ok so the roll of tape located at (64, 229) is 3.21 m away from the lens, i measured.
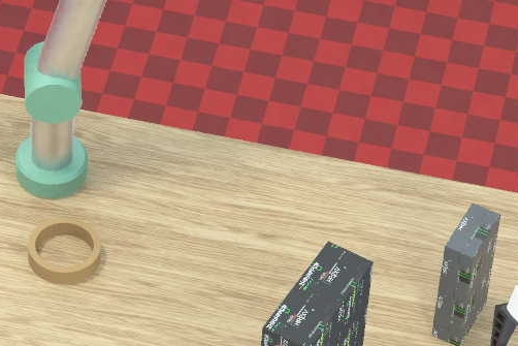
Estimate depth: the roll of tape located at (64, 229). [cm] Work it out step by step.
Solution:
Depth ≈ 321.0 cm (from the question)
So the depth is 321.0 cm.
